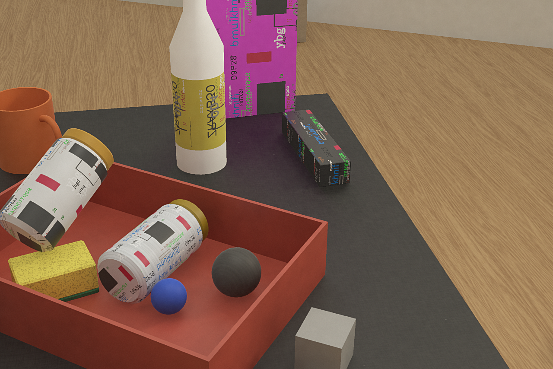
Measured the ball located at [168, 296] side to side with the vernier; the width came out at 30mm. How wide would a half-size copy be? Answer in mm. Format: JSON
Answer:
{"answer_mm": 15}
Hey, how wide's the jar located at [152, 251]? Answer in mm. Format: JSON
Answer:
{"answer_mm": 51}
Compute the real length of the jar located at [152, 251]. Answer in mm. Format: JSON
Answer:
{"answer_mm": 114}
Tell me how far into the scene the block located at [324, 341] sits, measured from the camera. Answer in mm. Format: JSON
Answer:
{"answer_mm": 563}
